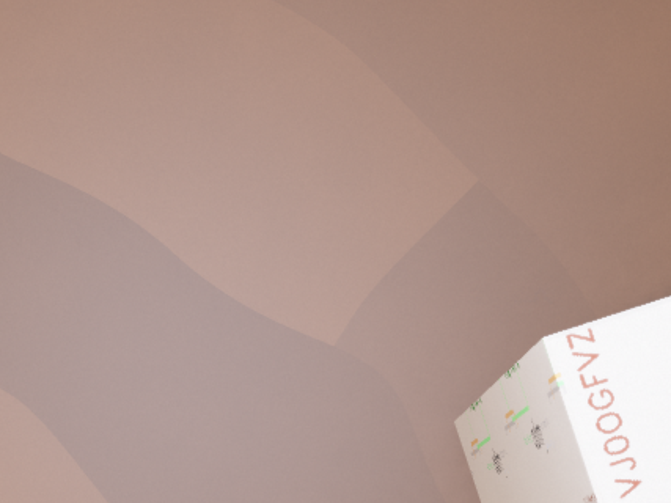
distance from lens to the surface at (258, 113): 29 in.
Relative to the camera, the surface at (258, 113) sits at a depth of 29 in.
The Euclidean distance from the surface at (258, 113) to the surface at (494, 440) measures 4.1 in.
